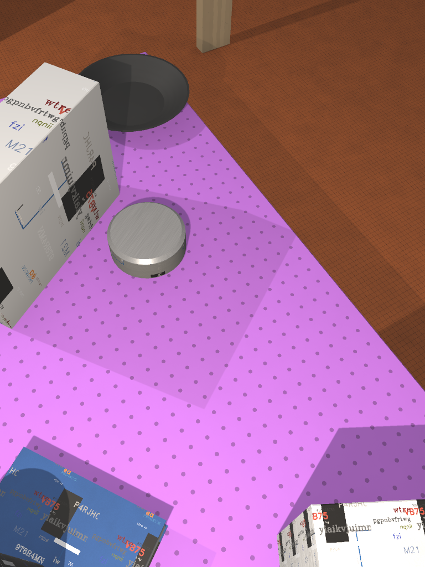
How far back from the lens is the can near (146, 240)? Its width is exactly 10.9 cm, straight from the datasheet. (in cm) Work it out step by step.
True size ~ 10.9 cm (from the question)
Opposite edges: (107, 240), (185, 240)
Size in the image = 185 - 107 = 78 px
Focal length ~ 530 px
Distance = focal length * true size / size in the image = 530 * 10.9 / 78 = 74.1 cm
